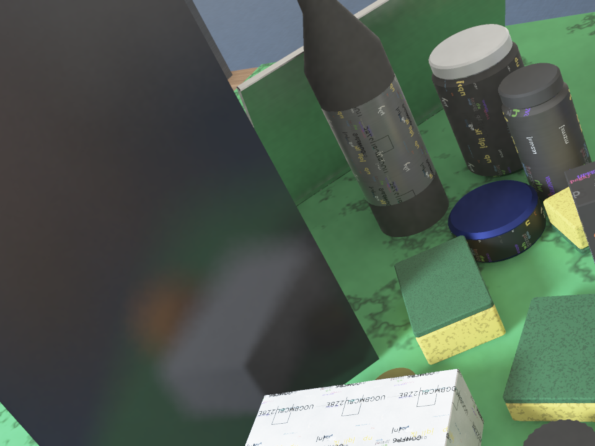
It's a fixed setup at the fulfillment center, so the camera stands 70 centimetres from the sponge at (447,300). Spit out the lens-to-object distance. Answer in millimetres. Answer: 700 mm.
